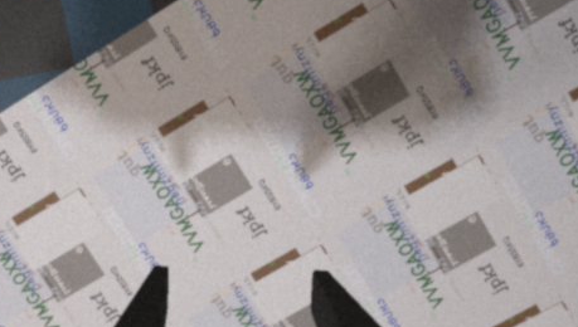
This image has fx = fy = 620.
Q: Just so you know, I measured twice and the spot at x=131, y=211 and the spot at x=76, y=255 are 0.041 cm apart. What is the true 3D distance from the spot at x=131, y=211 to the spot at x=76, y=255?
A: It looks closer to 2.6 cm, so I'd double-check that 0.041 cm.
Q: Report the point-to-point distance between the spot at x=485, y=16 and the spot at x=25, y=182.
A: about 16.5 cm
